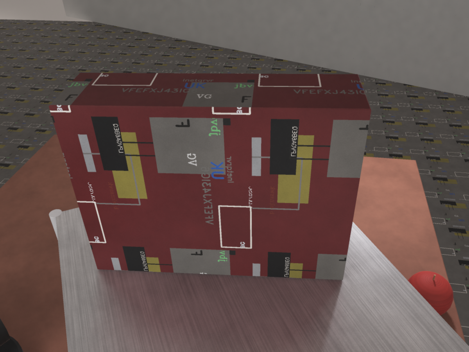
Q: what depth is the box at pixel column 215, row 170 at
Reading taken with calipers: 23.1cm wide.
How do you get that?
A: Real size ≈ 23.1 cm, as given
Endpoints: (67, 170), (359, 177)
Size in pixels = √((359 - 67)² + (177 - 170)²) = 292 px
Focal length ≈ 440 px
Depth = focal length × real size / size in pixels = 440 × 23.1 / 292 = 34.8 cm
